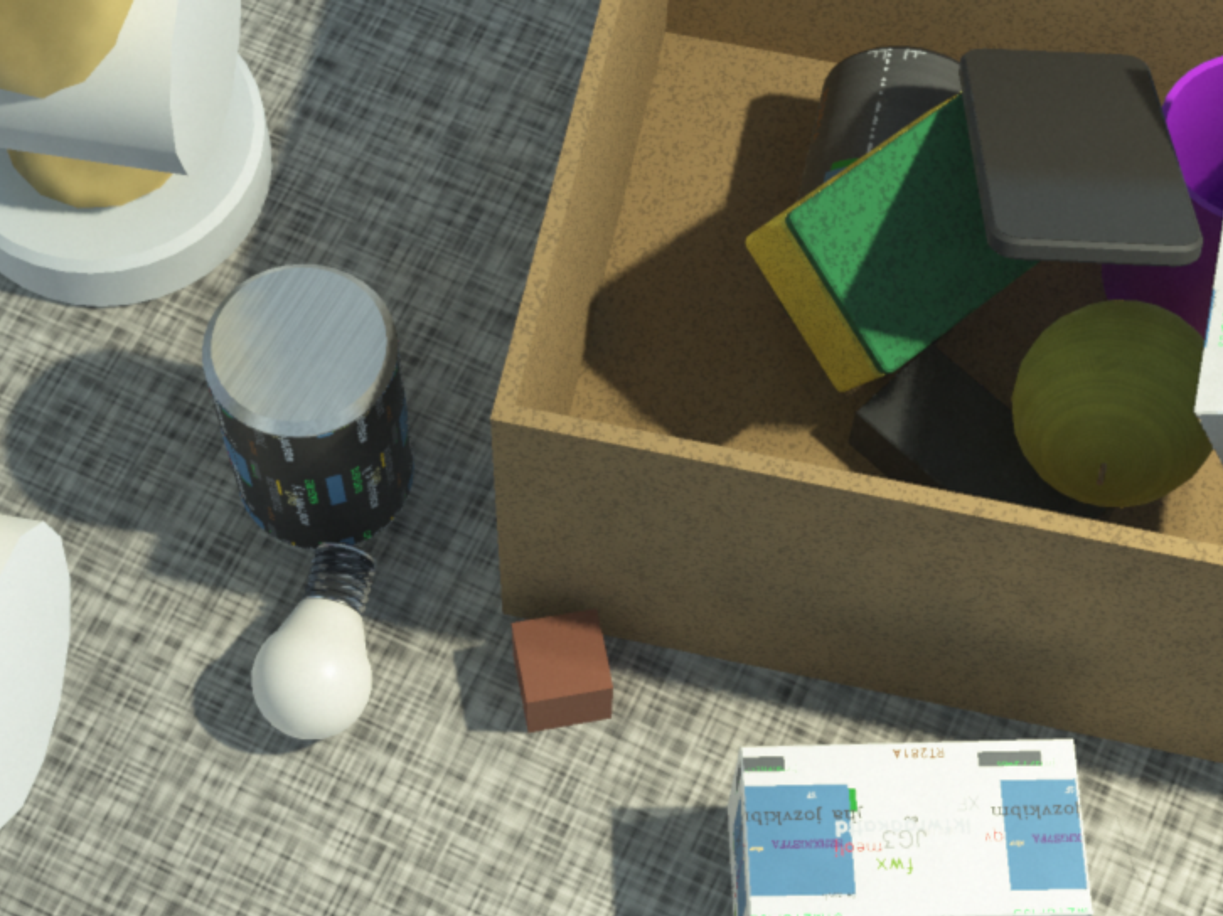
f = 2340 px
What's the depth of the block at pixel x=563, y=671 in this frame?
Approximately 90.8cm.

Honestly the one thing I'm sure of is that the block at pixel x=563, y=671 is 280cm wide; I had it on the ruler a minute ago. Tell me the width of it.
I think there's been a mix-up: it looks like 3.5cm, not 280cm.

